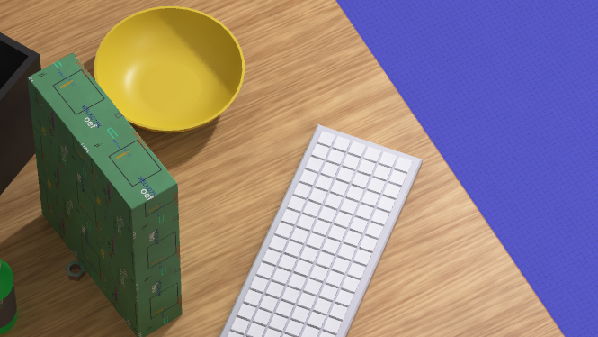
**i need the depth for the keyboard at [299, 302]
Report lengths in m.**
Roughly 3.27 metres

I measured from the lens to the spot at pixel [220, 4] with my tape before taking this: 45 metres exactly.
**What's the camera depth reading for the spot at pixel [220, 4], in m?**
Roughly 3.5 metres. The 45 metres figure must have the wrong number or unit.

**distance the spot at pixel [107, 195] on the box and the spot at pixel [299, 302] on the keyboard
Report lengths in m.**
Roughly 0.3 metres

